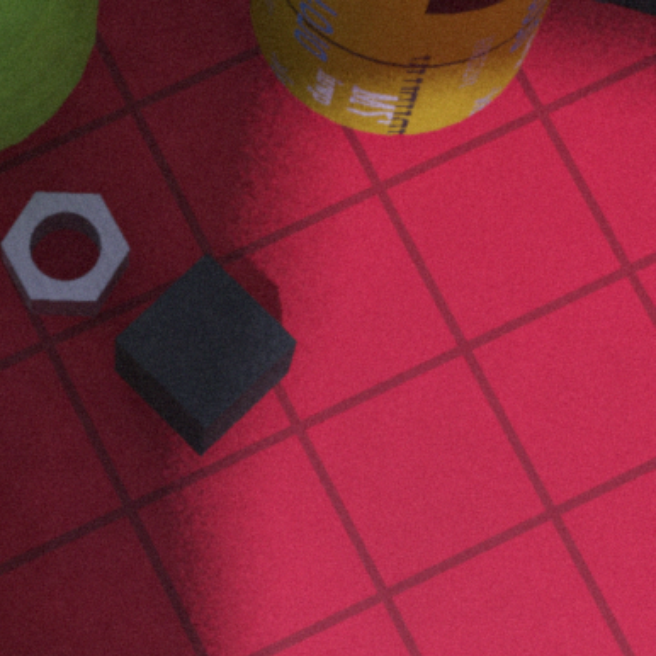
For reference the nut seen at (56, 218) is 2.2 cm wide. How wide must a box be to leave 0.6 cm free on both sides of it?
3.4 cm
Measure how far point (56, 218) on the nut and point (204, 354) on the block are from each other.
4.1 cm
